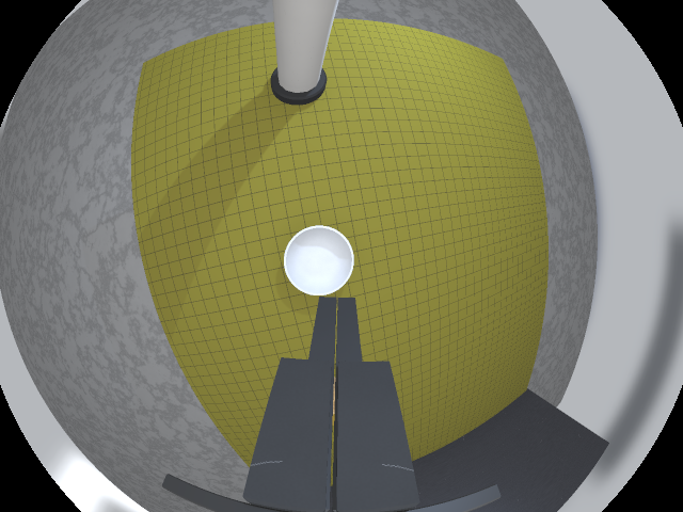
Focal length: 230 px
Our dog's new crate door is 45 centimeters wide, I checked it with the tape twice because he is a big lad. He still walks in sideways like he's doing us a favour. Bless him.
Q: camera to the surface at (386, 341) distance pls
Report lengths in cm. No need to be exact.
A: 38
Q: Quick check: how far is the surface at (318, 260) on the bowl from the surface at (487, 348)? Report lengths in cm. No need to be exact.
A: 46
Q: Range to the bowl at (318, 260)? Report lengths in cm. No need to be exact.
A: 33
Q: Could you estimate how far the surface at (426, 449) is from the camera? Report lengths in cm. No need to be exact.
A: 46
